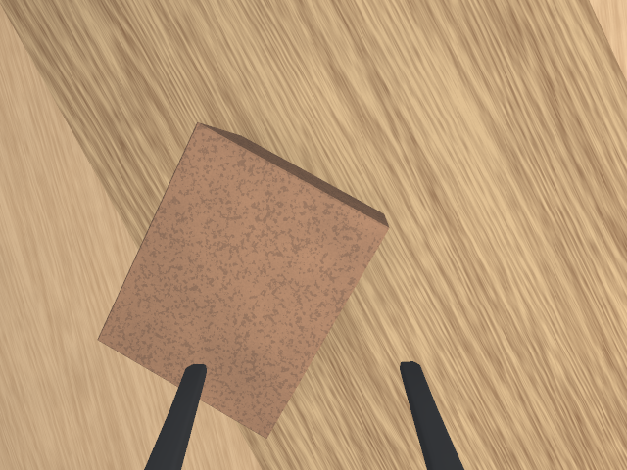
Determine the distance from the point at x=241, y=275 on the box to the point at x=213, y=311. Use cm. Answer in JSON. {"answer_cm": 2.2}
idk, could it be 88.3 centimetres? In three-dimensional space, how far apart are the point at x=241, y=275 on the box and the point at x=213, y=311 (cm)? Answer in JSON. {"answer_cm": 2.2}
